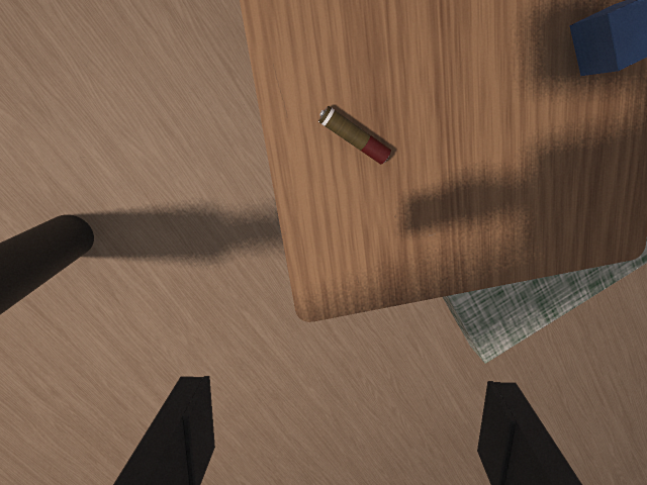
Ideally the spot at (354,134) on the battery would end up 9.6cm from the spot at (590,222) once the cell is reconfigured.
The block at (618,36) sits 21.1cm from the camera.
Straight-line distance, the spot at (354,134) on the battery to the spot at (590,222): 17.9cm.
